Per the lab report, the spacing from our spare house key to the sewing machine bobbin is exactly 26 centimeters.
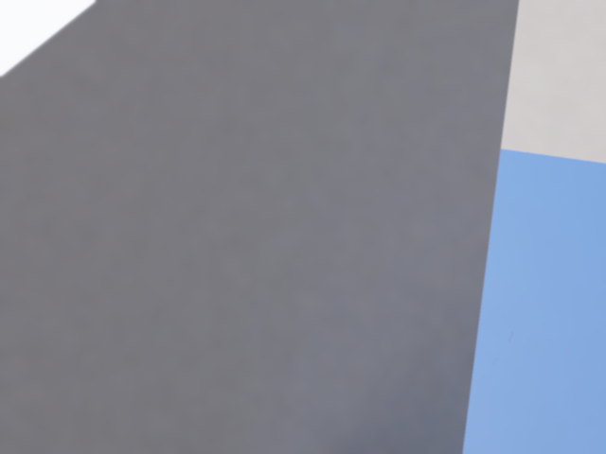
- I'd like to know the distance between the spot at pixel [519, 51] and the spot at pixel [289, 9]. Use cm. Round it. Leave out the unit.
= 175
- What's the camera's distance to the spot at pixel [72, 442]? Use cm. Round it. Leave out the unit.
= 54
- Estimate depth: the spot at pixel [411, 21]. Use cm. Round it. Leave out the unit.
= 57
